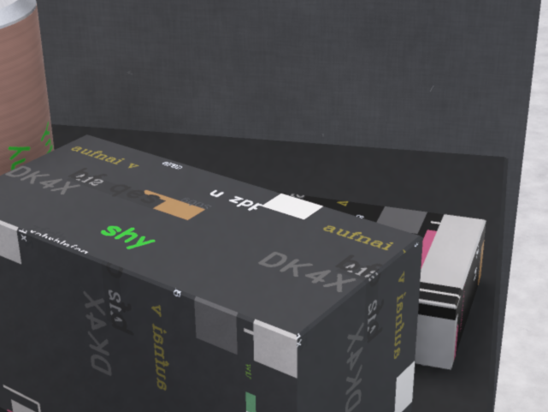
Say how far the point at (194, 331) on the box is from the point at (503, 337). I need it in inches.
61.7 inches

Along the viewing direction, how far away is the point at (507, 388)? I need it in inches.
65.6 inches

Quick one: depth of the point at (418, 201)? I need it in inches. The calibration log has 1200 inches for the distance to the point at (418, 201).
About 19.7 inches, going by the photo. Is 1200 inches a typo?

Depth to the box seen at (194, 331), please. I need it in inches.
11.3 inches

